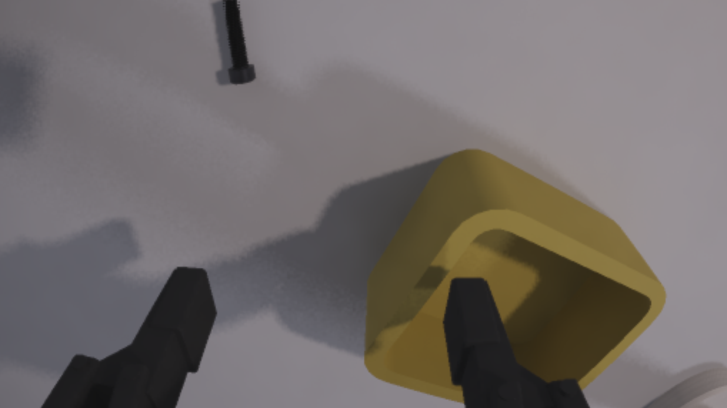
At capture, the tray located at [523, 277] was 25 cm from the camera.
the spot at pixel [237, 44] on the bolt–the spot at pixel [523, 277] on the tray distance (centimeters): 19.6
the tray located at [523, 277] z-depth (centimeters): 25
